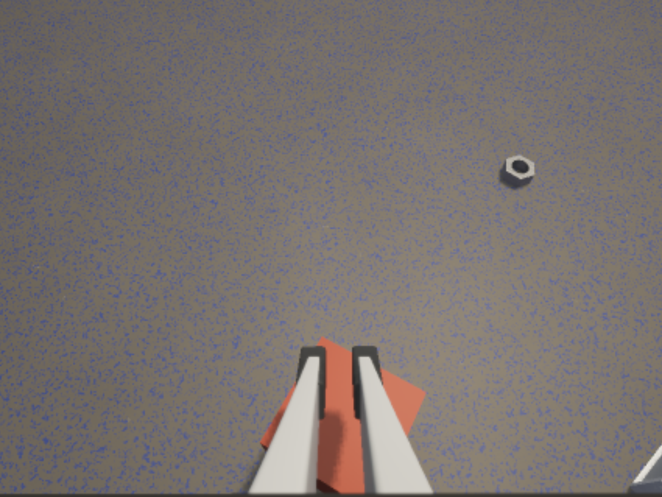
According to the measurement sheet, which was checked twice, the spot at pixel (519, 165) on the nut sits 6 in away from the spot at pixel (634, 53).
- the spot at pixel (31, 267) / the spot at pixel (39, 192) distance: 2 in.
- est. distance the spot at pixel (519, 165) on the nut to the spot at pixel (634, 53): 6 in.
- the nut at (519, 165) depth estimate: 11.5 in.
